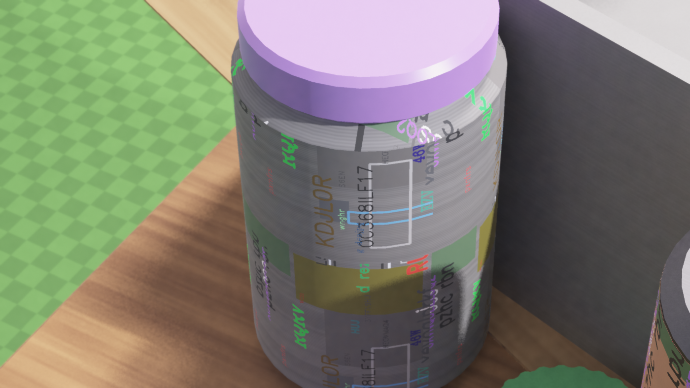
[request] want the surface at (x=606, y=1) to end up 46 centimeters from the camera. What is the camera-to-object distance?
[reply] Close to 59 centimeters.
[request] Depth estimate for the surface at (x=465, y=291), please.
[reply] About 43 centimeters.
